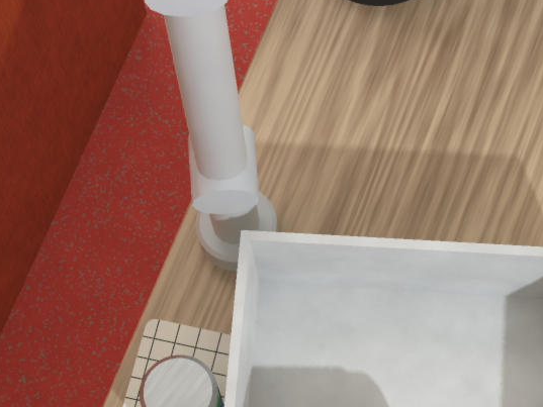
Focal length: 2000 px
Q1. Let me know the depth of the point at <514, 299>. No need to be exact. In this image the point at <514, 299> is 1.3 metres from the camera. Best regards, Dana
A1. 1.3 metres.

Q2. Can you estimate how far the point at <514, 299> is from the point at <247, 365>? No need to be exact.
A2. 0.2 metres.

